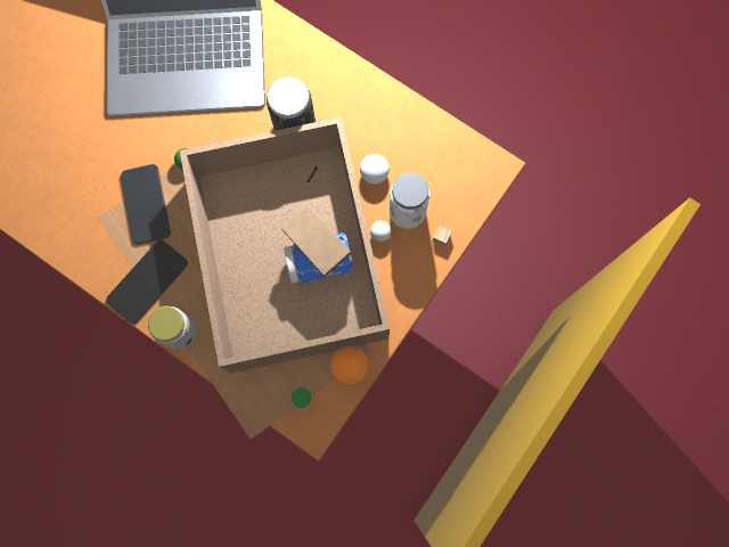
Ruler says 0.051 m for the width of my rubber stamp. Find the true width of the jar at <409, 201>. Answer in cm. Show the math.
Depth ≈ 148.2 cm
Edge pixels: (390, 201), (427, 201)
Apparent size = 427 − 390 = 37 px
Focal length ≈ 840 px
Physical size = depth × apparent size / focal length = 148.2 × 37 / 840 = 6.5 cm
